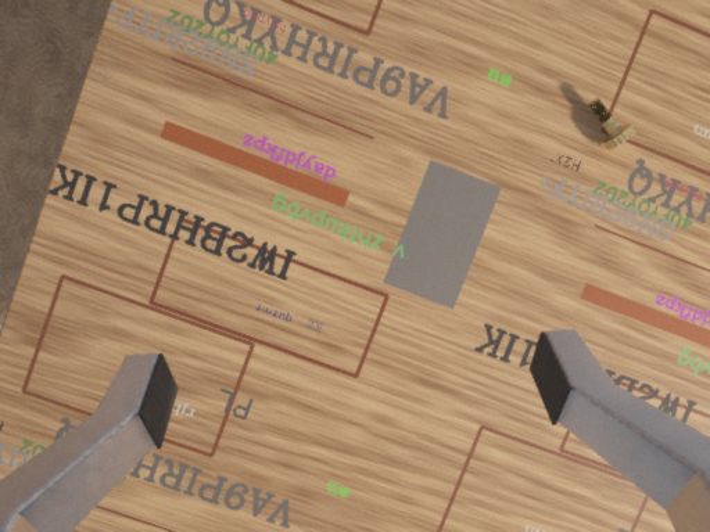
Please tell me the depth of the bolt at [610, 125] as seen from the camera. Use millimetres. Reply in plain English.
Close to 227 millimeters.
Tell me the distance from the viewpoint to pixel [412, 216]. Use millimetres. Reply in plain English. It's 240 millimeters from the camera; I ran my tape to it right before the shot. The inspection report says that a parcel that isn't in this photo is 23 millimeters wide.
From what you told me, 240 millimeters.
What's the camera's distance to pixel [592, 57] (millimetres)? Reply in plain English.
Depth: 237 millimeters.
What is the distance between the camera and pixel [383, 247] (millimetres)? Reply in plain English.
That's 241 millimeters.
